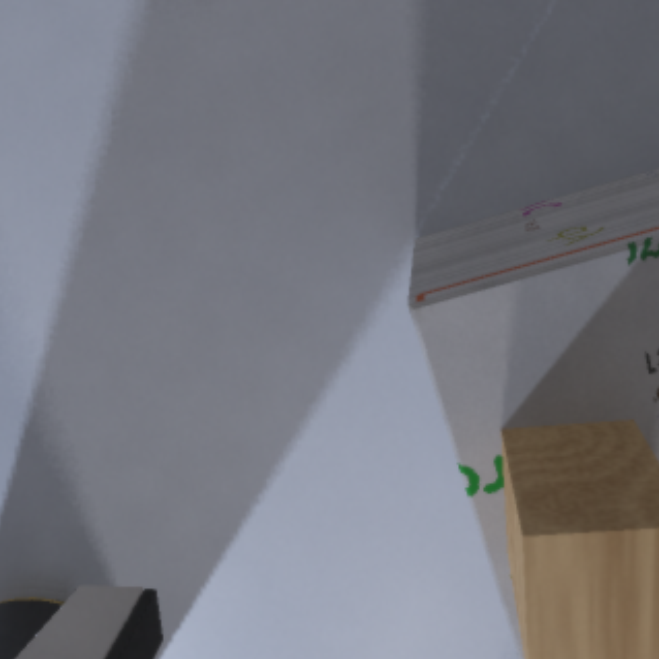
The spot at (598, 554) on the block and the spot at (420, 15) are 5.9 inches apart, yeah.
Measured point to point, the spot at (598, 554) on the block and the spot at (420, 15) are 5.9 inches apart.
